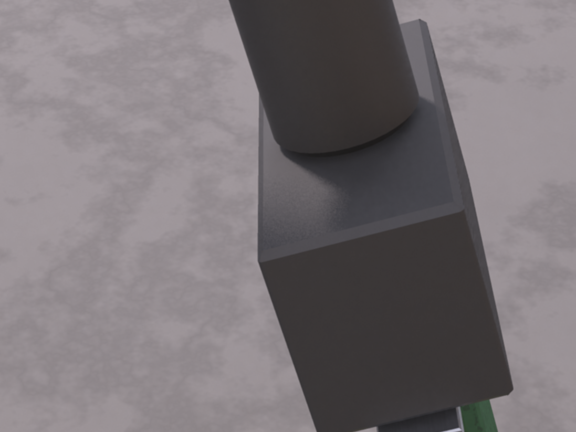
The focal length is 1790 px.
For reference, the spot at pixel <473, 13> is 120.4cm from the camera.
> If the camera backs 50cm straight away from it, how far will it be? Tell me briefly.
Going by the figure you gave, it's 170.4cm.
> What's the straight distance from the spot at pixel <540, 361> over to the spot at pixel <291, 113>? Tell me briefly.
I get 39.6cm.
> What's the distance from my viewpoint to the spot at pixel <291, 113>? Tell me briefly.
It's 59cm away.
